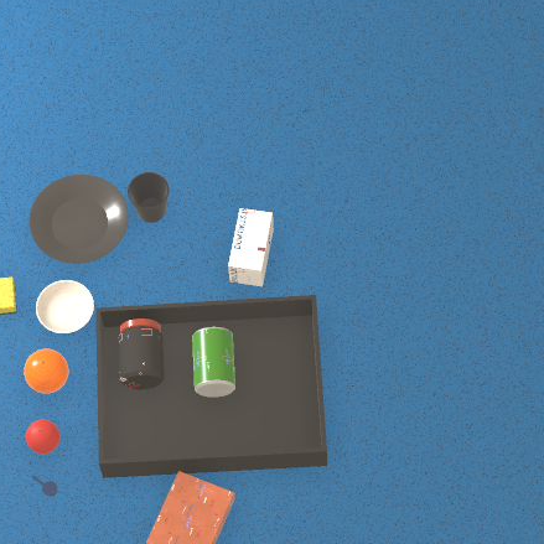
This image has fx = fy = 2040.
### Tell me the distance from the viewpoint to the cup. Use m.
Approx. 3.88 m.

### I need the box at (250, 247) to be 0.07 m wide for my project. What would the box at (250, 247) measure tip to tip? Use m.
Approx. 0.14 m.

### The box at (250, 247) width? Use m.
Approx. 0.06 m.

